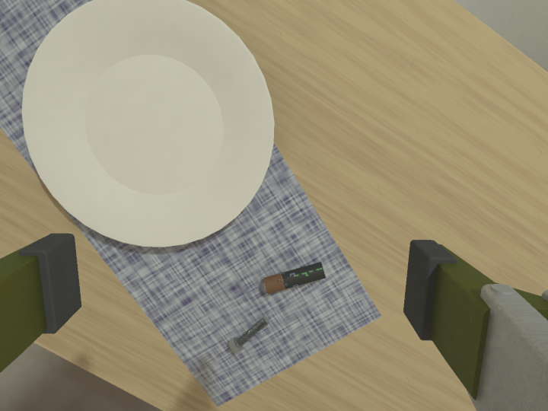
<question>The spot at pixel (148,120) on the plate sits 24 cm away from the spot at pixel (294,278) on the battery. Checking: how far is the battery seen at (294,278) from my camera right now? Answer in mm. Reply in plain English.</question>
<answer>468 millimetres.</answer>
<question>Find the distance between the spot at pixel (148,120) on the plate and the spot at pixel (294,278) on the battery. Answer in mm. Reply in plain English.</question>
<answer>240 millimetres, as you mentioned.</answer>
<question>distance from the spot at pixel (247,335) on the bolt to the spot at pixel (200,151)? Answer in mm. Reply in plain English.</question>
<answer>Straight line: 228 millimetres.</answer>
